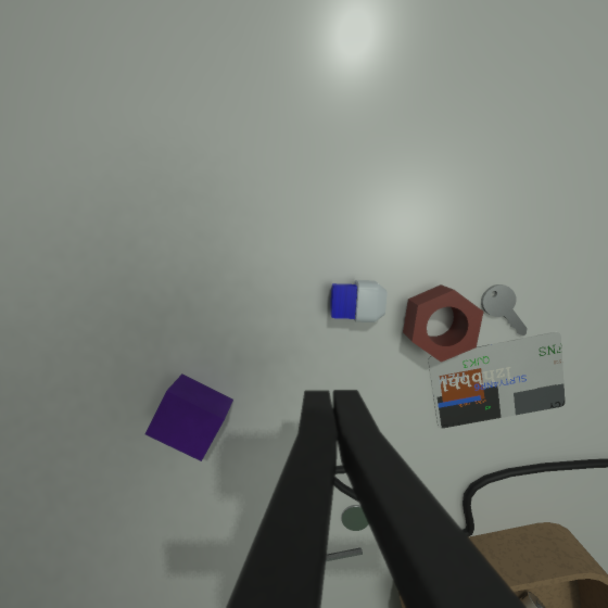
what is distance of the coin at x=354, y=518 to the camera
Maybe 24.6 cm.
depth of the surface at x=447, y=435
It's about 23.4 cm away.
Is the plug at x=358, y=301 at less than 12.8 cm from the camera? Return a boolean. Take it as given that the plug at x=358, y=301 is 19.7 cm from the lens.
False
